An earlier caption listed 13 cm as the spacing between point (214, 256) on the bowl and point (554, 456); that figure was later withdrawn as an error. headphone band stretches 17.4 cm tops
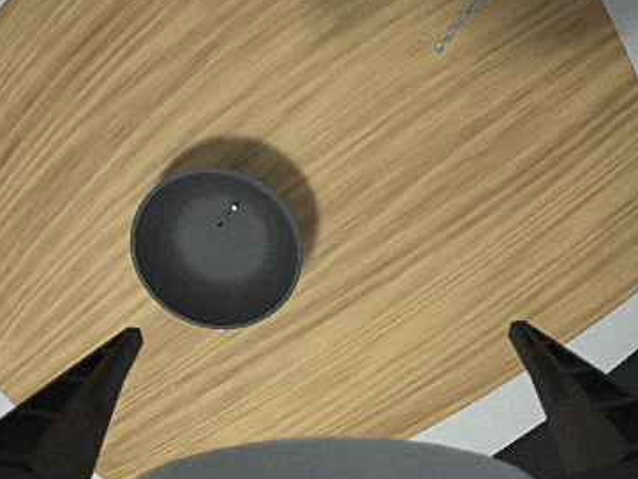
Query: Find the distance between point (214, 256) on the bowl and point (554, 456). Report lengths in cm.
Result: roughly 180.3 cm
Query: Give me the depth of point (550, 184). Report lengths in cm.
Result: 27.1 cm or so.
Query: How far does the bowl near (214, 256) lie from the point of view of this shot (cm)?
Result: 28.4 cm from the camera.
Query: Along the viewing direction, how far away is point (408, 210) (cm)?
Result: It's roughly 27.8 cm from the lens.
